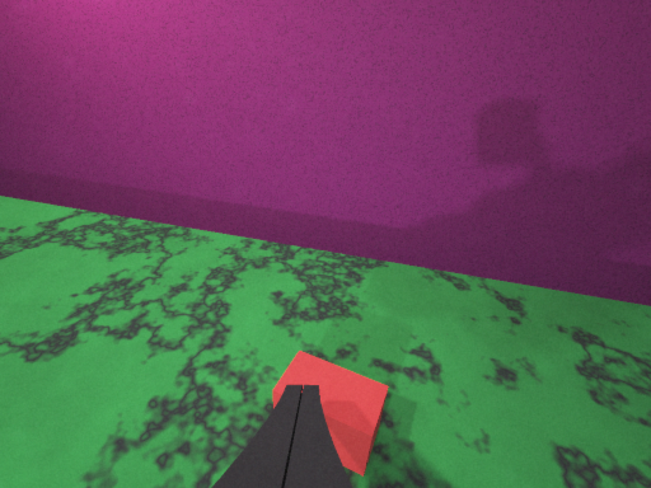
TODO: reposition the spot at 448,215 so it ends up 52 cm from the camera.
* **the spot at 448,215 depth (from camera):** 64 cm
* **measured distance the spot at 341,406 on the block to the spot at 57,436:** 16 cm
